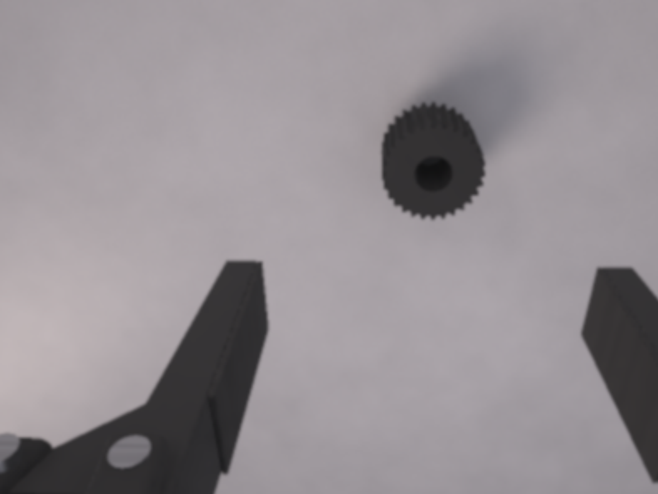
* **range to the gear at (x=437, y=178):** 182 millimetres
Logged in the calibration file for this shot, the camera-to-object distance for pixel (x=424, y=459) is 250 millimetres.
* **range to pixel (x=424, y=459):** 250 millimetres
